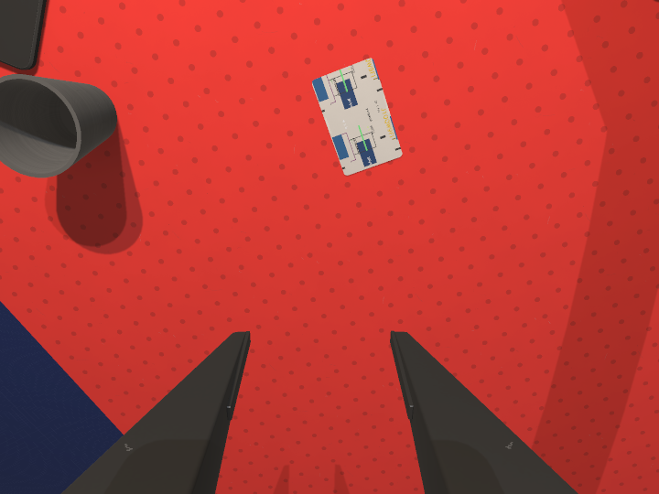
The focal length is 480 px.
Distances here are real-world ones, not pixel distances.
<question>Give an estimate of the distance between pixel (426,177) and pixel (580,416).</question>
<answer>328 mm.</answer>
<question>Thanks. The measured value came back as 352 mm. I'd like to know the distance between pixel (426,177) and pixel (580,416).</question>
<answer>352 mm.</answer>
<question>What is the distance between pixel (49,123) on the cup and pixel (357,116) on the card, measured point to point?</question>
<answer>274 mm.</answer>
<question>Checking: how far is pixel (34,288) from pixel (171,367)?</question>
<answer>168 mm.</answer>
